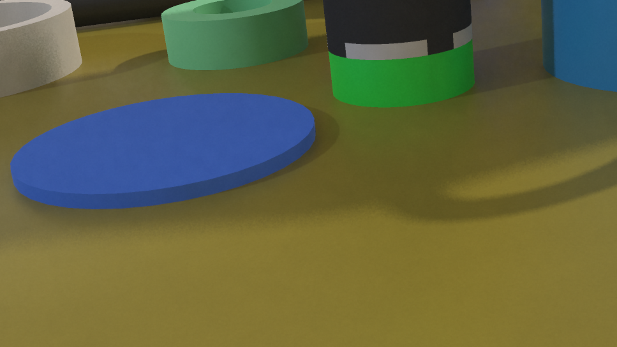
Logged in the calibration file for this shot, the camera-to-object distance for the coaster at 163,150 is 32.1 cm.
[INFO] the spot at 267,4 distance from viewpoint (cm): 48
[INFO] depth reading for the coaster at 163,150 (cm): 32.1
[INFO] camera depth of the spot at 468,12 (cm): 35.9
